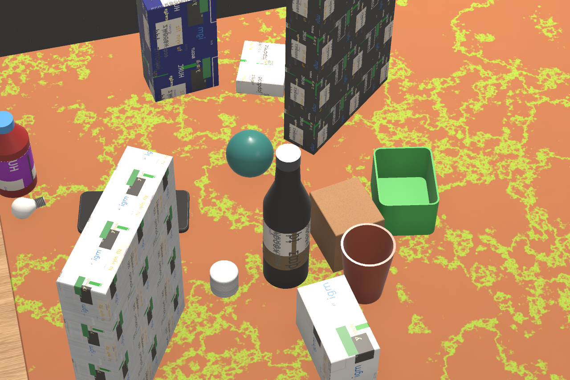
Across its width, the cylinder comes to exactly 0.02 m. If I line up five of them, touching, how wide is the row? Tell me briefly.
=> That comes to 0.1 m.
